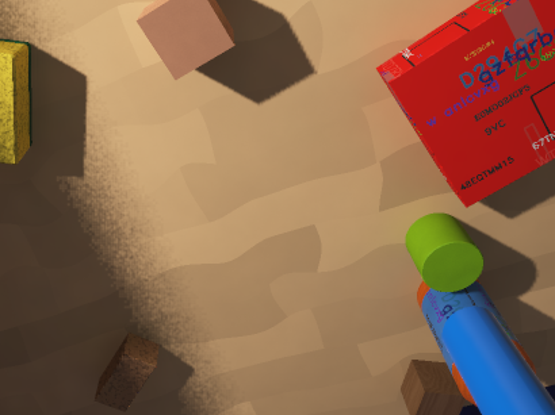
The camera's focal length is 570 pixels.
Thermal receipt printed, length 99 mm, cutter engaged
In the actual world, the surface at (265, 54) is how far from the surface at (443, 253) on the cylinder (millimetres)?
215

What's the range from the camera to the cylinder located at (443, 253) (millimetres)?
481

